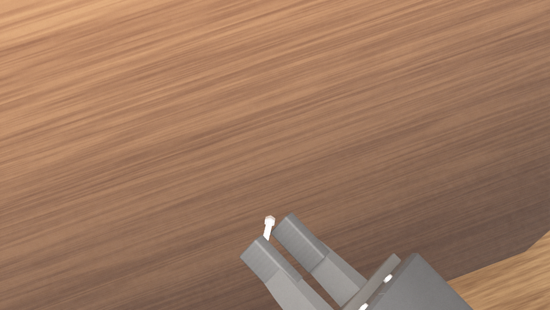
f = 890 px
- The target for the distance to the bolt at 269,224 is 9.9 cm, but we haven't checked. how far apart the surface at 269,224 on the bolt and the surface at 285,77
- About 9.5 cm, straight-line.
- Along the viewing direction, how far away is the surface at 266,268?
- Close to 40.7 cm.
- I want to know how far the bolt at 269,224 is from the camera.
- 43.1 cm.
